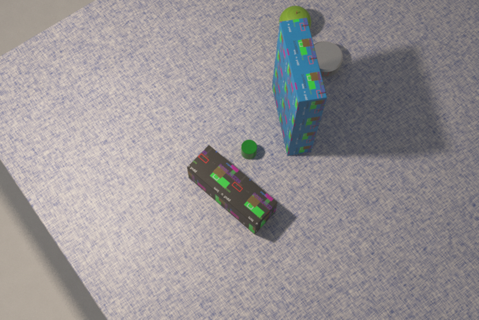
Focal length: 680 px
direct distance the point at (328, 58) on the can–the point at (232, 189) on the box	1.4 feet
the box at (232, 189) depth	4.8 feet
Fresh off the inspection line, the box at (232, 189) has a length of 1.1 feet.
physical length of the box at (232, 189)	1.1 feet
